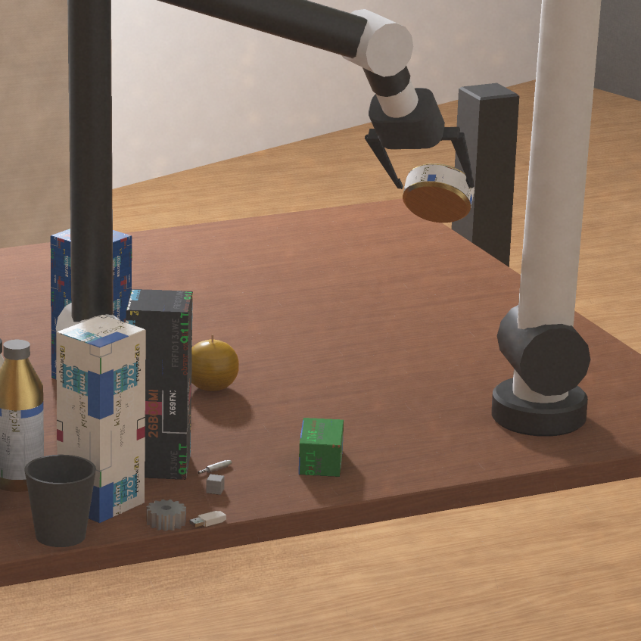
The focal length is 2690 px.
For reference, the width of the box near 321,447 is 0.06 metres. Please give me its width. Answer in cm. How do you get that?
Physical size = 6.0 cm (as stated)
There's nothing to calculate: the width is 6.0 cm.
